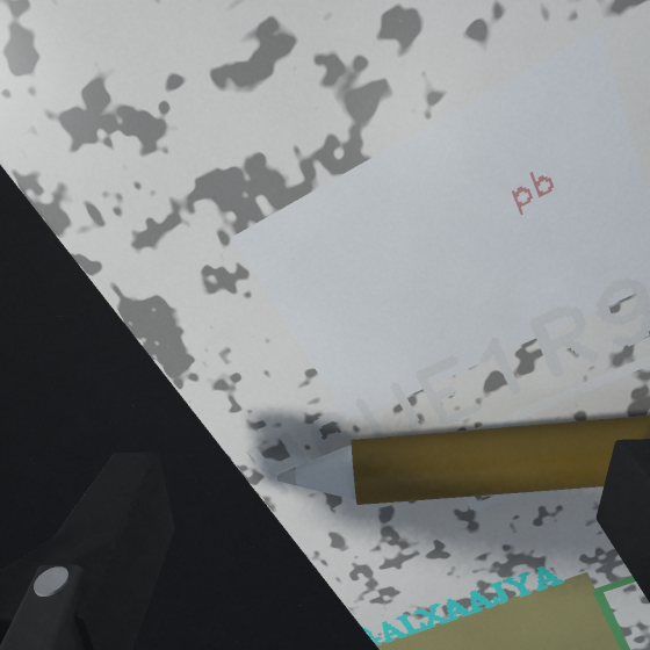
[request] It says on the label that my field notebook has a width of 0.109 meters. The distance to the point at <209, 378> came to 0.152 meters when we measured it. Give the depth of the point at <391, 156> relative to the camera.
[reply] approximately 0.125 meters
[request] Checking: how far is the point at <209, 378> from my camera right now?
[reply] 0.152 meters
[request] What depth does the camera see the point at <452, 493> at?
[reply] approximately 0.145 meters
